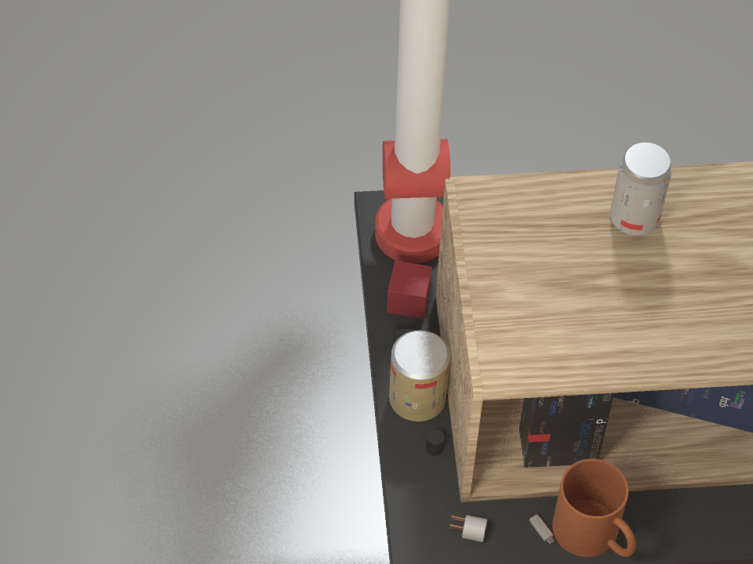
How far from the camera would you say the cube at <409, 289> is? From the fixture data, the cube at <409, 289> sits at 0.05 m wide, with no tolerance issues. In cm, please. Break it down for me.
True size ≈ 5.0 cm (given)
Opposite edges: (389, 286), (429, 293)
Size in the image = √((429 − 389)² + (293 − 286)²) = 41 px
Focal length ≈ 1870 px
Distance from the camera = focal length × true size ÷ size in the image = 1870 × 5.0 ÷ 41 = 228.0 cm
